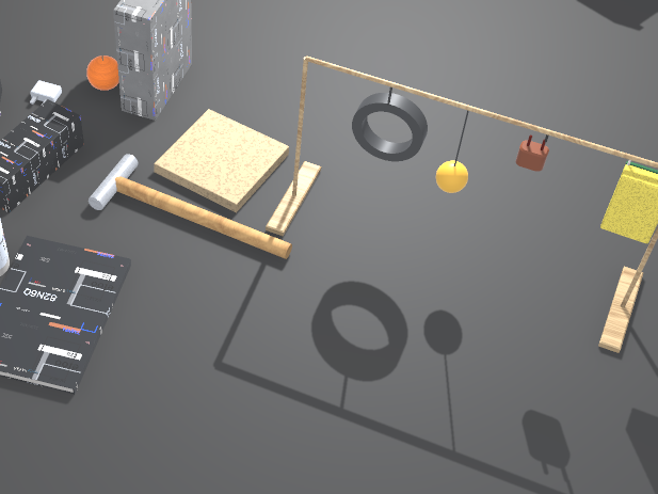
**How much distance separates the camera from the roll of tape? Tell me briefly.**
It's roughly 1.56 m from the lens.

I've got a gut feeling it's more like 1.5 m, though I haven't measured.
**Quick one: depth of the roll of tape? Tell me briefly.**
Roughly 1.56 m from the viewpoint.

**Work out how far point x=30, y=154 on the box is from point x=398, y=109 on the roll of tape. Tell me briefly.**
Estimated: 0.58 m.

